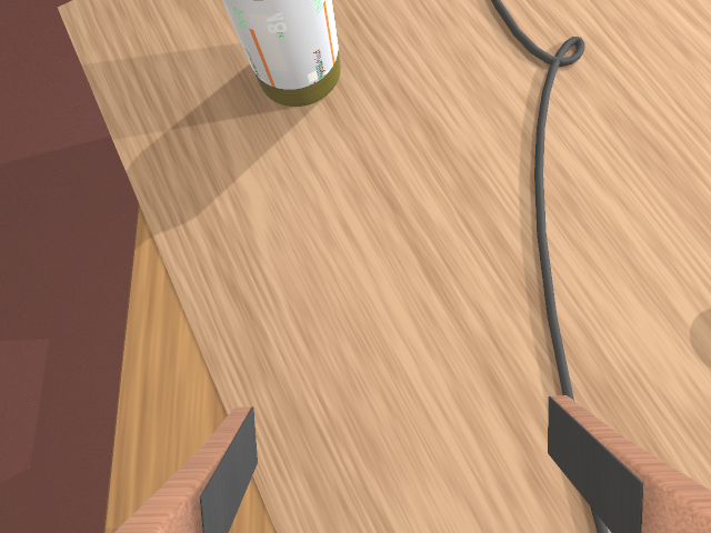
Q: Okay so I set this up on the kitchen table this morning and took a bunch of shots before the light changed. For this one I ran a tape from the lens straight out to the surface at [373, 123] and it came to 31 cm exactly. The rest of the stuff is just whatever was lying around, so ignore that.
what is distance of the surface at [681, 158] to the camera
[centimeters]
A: 28.7 cm
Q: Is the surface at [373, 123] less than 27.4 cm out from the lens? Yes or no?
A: no
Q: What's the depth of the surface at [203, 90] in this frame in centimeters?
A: 32.8 cm
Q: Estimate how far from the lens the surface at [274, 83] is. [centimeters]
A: 29.5 cm
